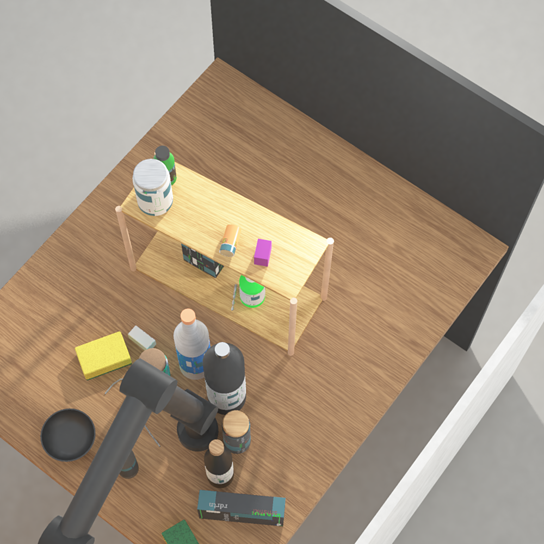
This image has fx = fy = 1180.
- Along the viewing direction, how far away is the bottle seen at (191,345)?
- about 2.52 meters
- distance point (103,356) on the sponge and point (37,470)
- about 0.81 meters
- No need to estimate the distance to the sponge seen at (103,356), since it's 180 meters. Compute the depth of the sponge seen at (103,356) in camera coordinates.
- I think there's been a mix-up: it looks like 2.68 meters, not 180 meters.
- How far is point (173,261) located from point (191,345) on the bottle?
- about 0.35 meters
